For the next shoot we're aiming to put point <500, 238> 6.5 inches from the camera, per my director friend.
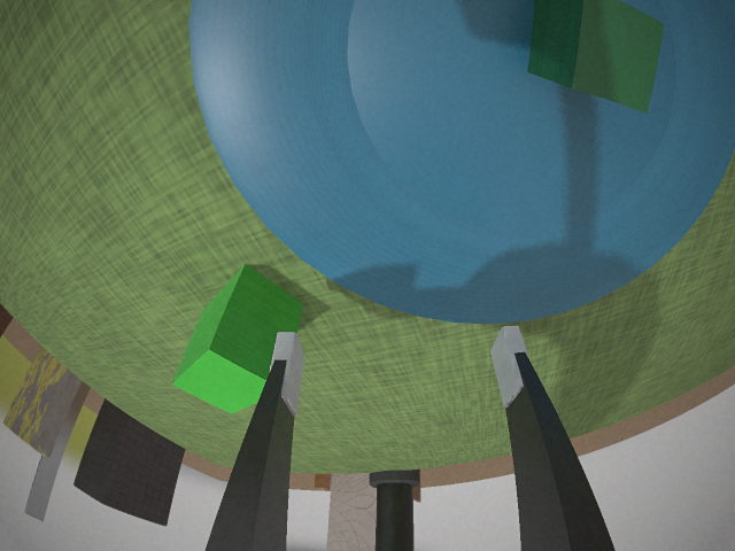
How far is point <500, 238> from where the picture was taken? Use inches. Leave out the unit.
5.8

